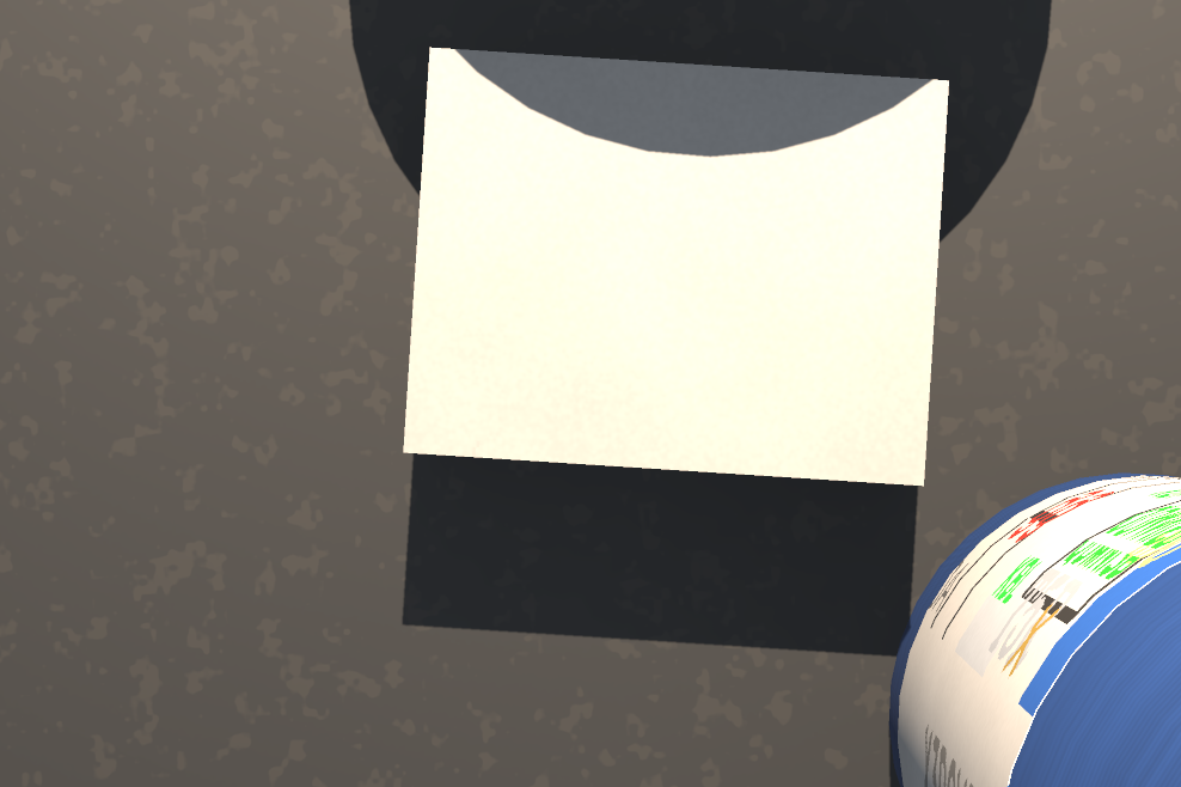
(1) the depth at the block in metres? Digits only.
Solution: 0.301
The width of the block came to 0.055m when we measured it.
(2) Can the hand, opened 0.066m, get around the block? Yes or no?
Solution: yes
